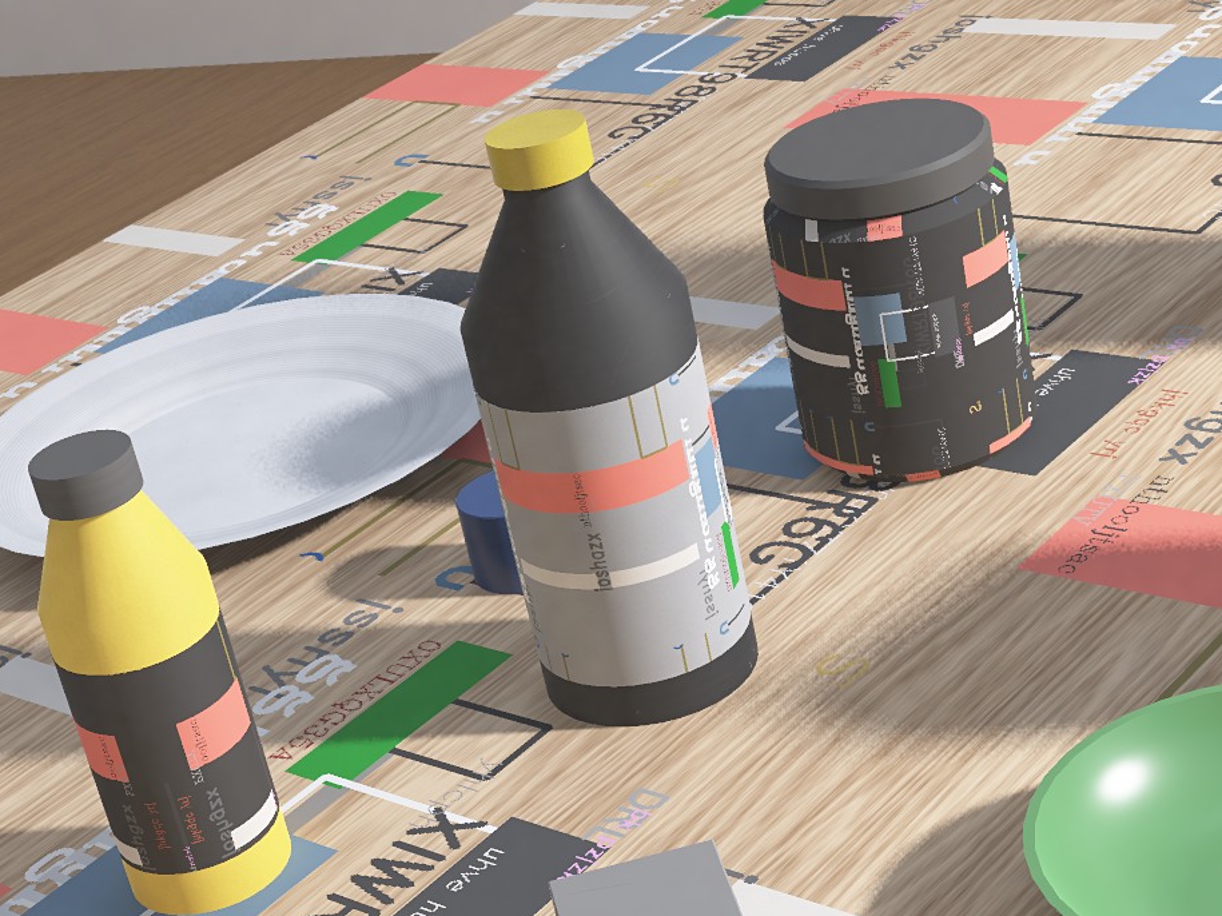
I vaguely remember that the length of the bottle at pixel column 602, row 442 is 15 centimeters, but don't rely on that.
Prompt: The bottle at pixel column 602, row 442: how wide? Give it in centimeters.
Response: 6.8

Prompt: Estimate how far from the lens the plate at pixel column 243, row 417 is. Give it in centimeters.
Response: 108.9

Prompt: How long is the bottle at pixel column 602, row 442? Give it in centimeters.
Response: 19.2

